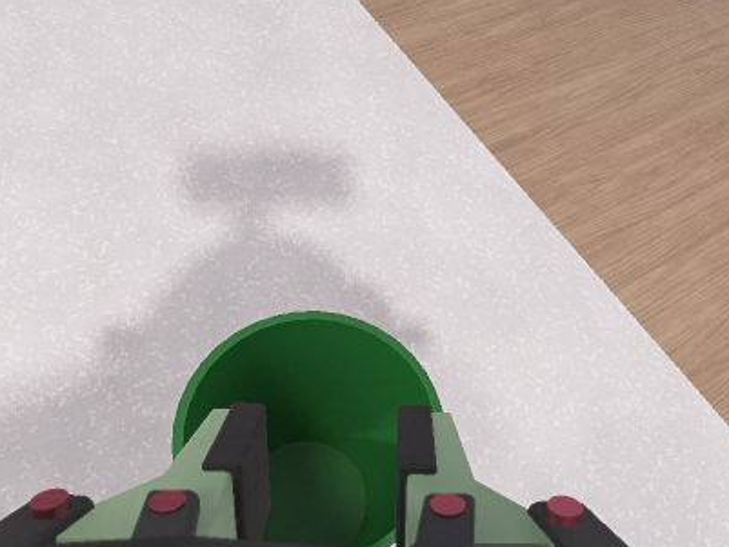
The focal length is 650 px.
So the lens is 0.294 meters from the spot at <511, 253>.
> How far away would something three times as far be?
It works out to 0.882 meters.
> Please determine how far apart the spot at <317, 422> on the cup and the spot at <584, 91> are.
Straight line: 1.314 meters.
